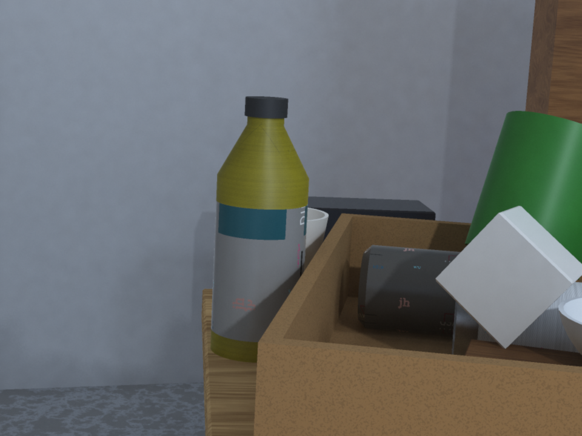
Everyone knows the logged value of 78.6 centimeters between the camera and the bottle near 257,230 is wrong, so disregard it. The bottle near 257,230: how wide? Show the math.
Depth ≈ 71.7 cm
Endpoints: (215, 227), (305, 231)
Size in pixels = √((305 − 215)² + (231 − 227)²) = 90 px
Focal length ≈ 1020 px
Physical size = depth × size in pixels / focal length = 71.7 × 90 / 1020 = 6.3 cm
